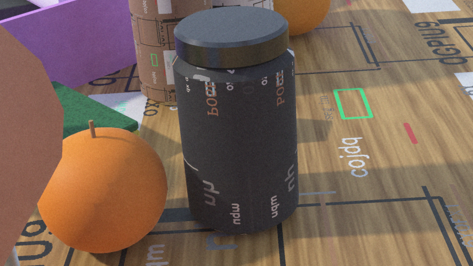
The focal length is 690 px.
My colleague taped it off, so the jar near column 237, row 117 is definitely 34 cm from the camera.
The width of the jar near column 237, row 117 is 6 cm.
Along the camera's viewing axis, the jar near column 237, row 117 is 34 cm out.
